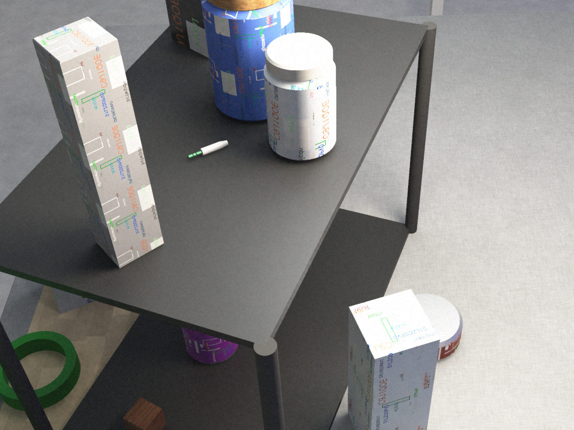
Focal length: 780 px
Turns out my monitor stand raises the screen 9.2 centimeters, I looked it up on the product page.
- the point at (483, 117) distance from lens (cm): 129
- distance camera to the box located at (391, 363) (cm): 73.7
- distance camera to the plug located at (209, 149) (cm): 73.2
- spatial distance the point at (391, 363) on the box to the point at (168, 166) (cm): 28.1
